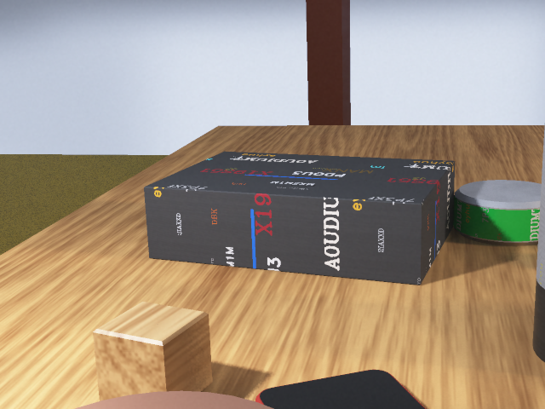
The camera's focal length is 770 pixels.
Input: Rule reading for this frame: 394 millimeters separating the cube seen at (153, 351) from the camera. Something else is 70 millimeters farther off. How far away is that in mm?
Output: That comes to 464 millimeters.
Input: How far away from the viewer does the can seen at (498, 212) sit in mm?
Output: 656 millimeters from the camera.
